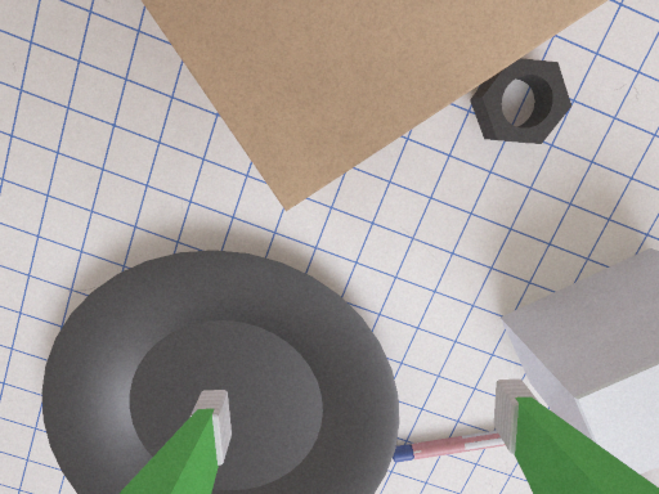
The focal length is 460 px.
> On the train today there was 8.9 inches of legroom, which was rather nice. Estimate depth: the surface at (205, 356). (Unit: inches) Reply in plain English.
I'd say 8.9 inches.
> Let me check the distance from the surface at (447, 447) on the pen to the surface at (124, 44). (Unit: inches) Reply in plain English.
I'd say 9.6 inches.
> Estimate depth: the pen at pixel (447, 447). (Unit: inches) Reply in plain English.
Somewhere near 9.3 inches.
